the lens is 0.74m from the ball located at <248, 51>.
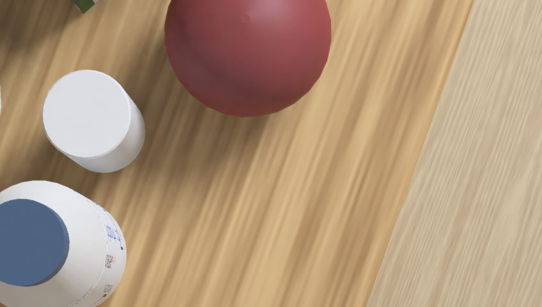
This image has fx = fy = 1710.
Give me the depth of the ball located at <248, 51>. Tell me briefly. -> 0.74m, going by the figure you gave.
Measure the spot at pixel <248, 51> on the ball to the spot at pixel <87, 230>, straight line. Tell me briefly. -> 0.107m
